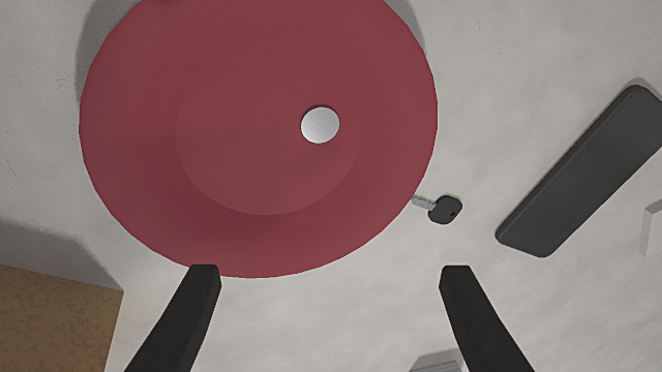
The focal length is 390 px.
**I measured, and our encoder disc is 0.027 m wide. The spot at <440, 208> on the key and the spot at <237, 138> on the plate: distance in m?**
0.154

